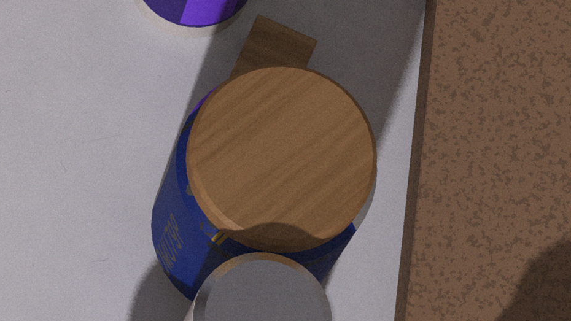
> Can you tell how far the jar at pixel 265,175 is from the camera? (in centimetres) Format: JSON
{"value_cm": 116.2}
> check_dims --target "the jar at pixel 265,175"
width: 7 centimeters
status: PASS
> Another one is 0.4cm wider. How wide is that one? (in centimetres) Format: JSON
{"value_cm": 7.4}
